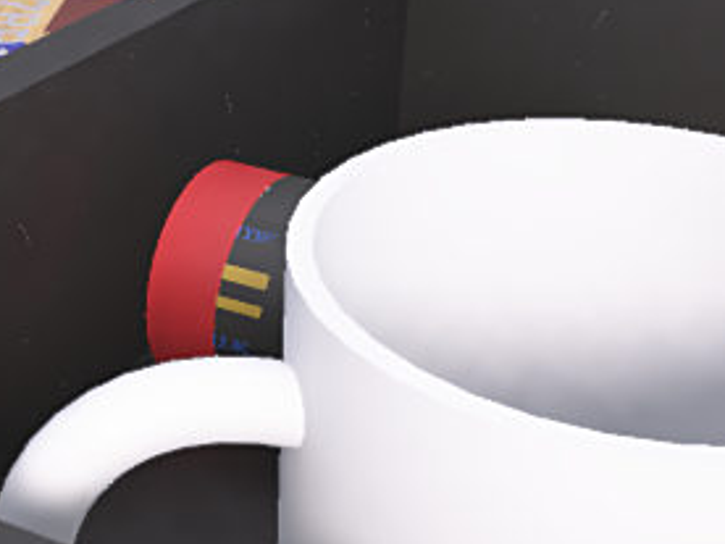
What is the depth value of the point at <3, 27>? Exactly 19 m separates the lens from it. That 19 m doesn't fit this picture. I'd estimate 19 inches.
